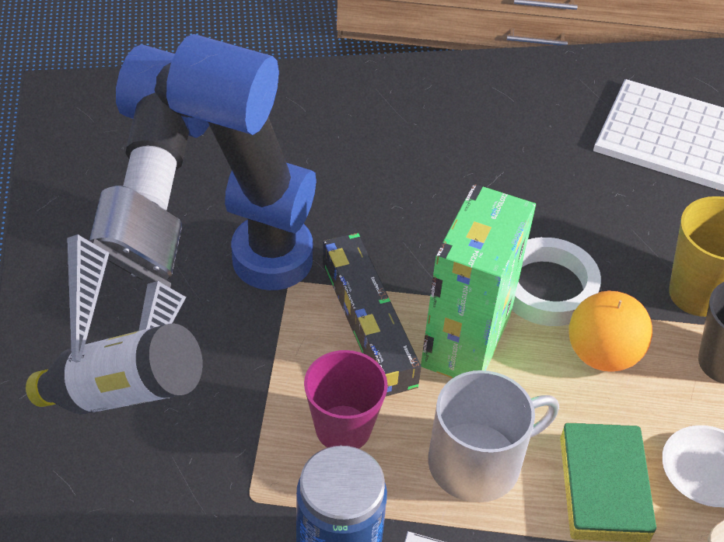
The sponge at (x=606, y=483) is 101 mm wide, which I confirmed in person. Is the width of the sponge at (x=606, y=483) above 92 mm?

yes

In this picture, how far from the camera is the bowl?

1460 mm

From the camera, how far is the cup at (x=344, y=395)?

1502 mm

